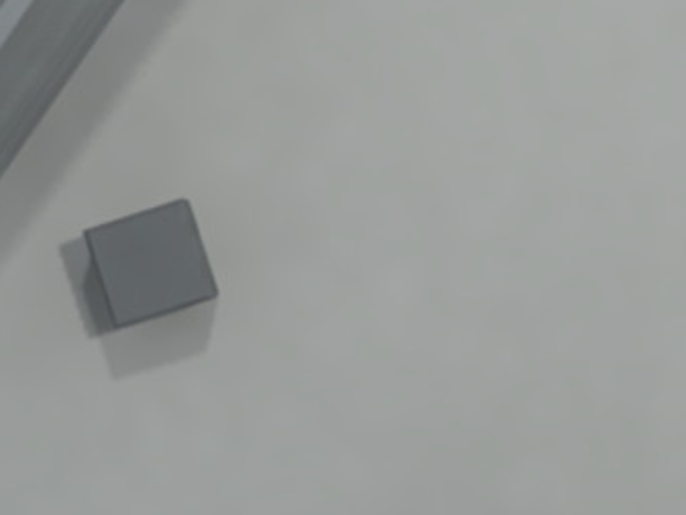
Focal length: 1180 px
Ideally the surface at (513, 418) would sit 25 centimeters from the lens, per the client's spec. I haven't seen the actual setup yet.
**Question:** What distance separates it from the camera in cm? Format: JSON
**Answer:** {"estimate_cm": 29.2}

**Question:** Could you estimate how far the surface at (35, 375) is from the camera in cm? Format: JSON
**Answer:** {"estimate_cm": 28.5}

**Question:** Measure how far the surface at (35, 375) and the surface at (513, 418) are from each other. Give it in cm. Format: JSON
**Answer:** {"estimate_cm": 11.8}

